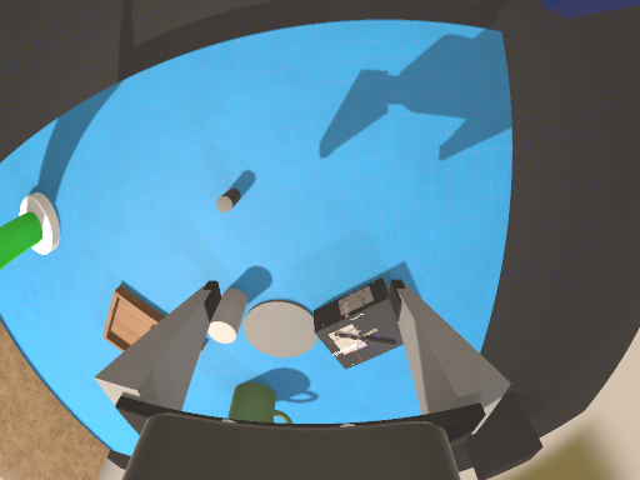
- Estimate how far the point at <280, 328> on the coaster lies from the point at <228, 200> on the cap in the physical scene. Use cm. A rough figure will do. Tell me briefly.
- ~17 cm
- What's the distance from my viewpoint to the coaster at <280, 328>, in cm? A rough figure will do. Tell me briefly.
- 32 cm, roughly.
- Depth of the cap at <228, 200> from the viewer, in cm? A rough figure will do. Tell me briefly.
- Roughly 23 cm from the viewpoint.
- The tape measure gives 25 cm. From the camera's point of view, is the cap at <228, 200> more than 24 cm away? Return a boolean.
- true
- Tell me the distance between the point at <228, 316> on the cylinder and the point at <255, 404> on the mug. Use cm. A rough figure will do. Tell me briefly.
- 19 cm
